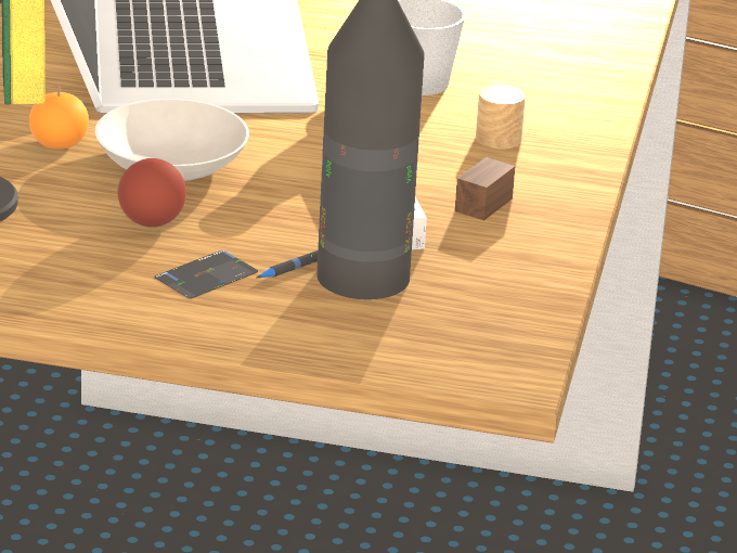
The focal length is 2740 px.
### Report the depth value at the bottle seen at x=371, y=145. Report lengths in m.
Around 2.48 meters.

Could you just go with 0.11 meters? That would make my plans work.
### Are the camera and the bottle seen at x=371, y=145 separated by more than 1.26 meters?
Yes.

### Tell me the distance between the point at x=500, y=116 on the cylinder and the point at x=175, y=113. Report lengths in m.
About 0.34 meters.

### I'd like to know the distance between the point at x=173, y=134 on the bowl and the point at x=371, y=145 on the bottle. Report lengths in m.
About 0.4 meters apart.

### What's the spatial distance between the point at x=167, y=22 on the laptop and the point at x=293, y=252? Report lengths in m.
Roughly 0.53 meters in a straight line.

